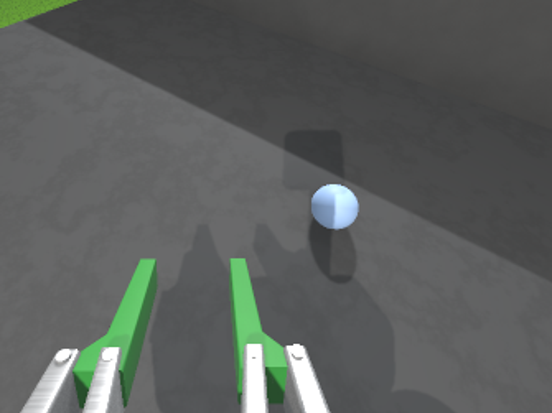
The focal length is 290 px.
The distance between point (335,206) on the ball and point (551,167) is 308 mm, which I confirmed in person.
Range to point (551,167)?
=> about 406 mm
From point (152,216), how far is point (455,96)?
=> about 454 mm
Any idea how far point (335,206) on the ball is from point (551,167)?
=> 308 mm
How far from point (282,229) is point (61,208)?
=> about 202 mm
